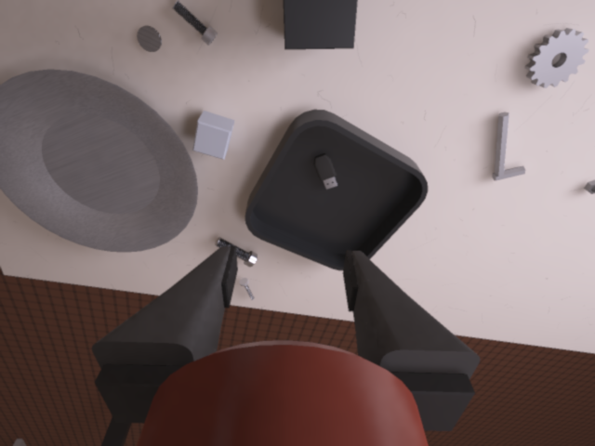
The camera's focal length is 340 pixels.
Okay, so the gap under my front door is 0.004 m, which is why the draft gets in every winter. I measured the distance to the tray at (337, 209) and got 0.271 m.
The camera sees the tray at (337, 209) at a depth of 0.271 m.
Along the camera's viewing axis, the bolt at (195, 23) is 0.188 m out.
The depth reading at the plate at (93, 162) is 0.241 m.
